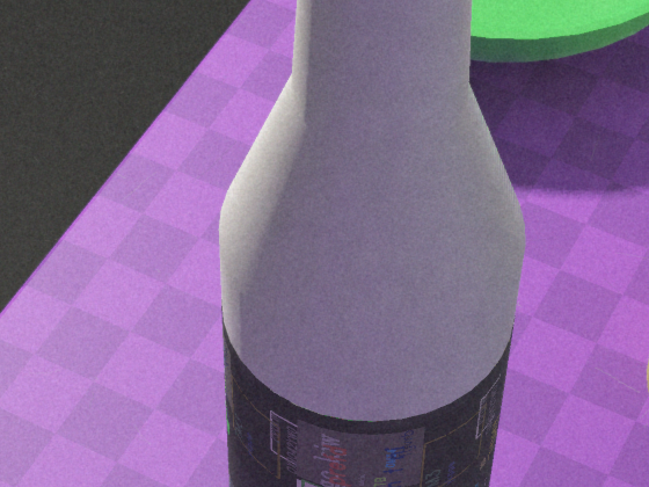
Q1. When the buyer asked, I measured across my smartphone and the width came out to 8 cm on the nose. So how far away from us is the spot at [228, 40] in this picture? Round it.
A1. Maybe 60 cm.

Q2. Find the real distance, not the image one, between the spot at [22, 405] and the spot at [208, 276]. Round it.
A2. Roughly 7 cm in a straight line.

